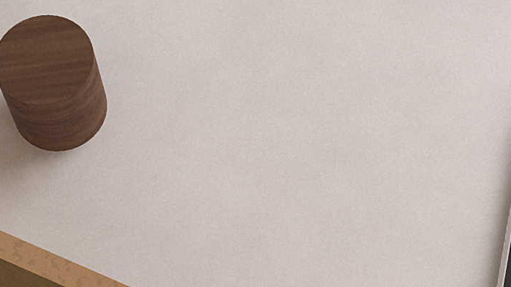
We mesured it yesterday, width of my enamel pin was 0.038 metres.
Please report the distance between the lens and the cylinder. The distance between the lens and the cylinder is 0.561 metres.
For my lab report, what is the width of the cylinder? The cylinder measures 0.038 metres across.
